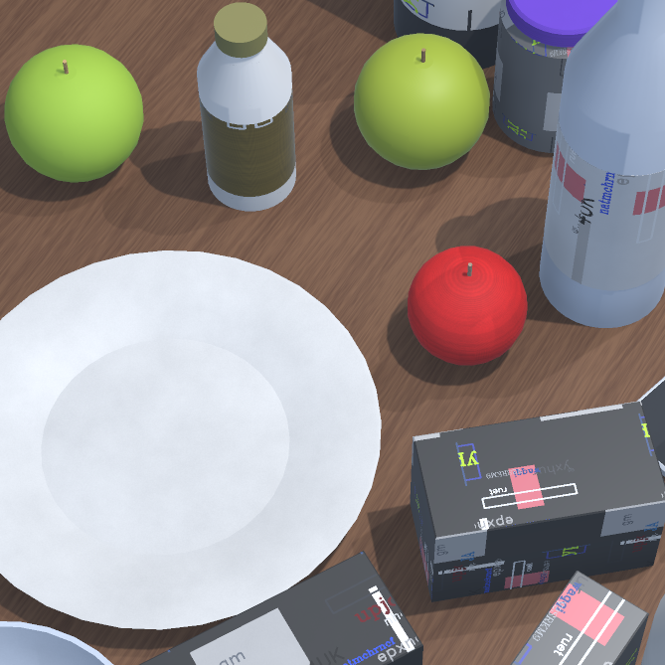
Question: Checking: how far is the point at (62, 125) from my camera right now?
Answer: 1.24 metres.

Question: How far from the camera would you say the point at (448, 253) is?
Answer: 1.19 metres.

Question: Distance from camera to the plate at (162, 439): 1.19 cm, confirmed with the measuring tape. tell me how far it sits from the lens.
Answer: It looks closer to 1.19 metres, so I'd double-check that 1.19 cm.

